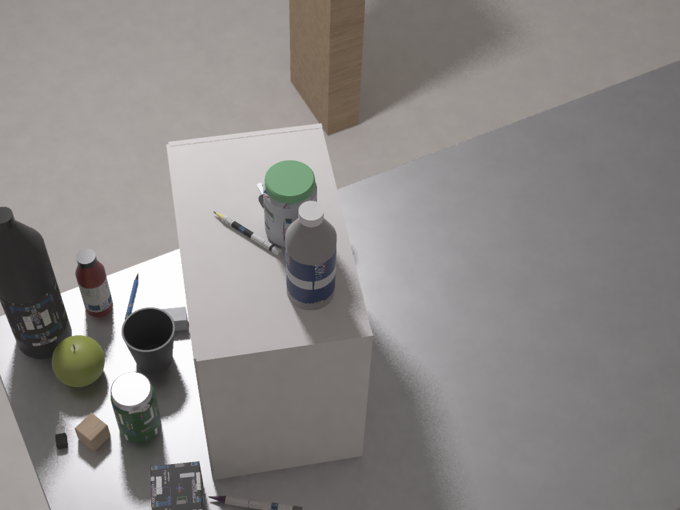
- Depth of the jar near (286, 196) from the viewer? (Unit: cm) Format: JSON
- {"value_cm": 138}
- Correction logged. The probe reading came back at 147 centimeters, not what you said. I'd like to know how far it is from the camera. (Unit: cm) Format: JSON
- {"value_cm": 147}
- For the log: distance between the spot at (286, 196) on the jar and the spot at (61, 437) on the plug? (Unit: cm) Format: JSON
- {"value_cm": 60}
